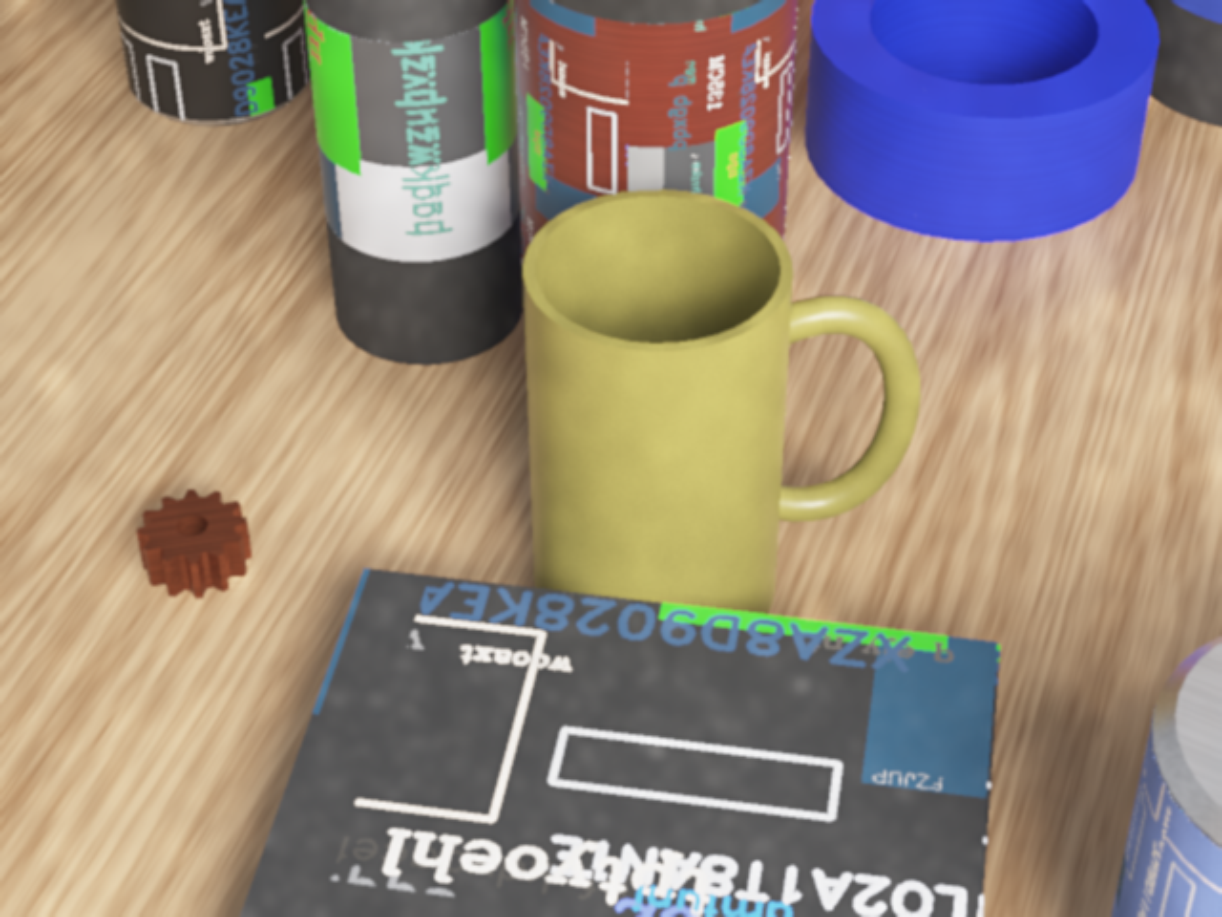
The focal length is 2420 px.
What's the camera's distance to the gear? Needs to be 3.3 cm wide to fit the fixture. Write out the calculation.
Real size: about 3.0 cm
Edges: (140, 553), (249, 535)
Size in pixels = sqrt((249 - 140)^2 + (553 - 535)^2) = 110 px
Depth = focal length * real size / size in pixels = 2420 * 3.0 / 110 = 66.0 cm
